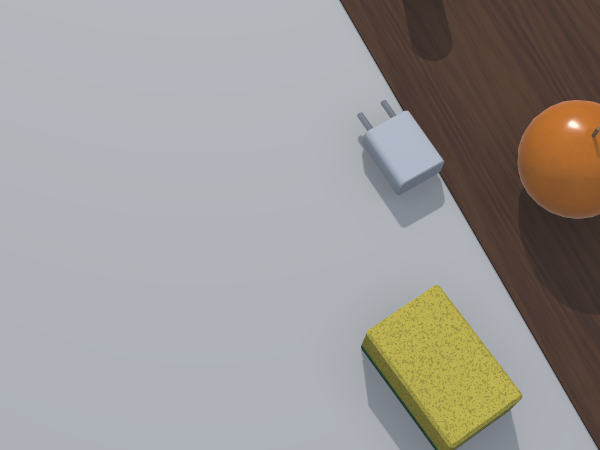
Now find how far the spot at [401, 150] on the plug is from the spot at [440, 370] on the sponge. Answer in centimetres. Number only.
15.3
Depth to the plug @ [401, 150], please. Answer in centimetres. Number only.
78.3
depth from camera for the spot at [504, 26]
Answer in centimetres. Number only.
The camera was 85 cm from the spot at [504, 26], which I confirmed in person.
85
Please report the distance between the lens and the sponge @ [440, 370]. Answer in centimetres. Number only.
72.1
